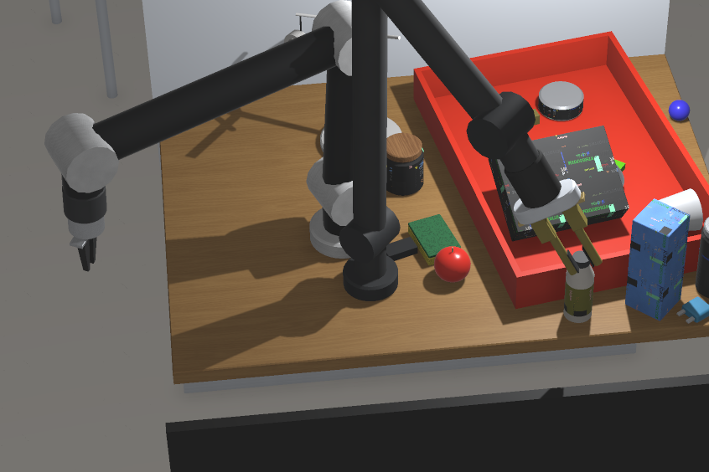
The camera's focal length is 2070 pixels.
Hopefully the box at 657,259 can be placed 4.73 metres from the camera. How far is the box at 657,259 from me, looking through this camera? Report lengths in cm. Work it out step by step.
Real size ≈ 9.4 cm
Opposite edges: (629, 256), (684, 262)
Size in the image = √((684 - 629)² + (262 - 256)²) = 55 px
Distance = focal length × real size / size in the image = 2070 × 9.4 / 55 = 353.8 cm
